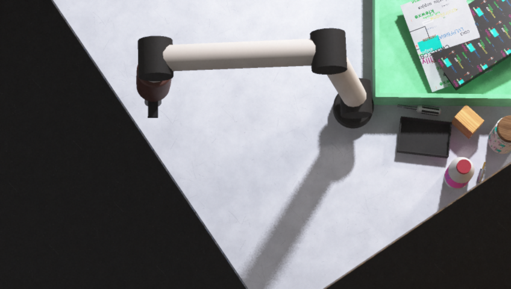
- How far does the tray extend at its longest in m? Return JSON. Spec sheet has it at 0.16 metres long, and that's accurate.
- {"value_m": 0.16}
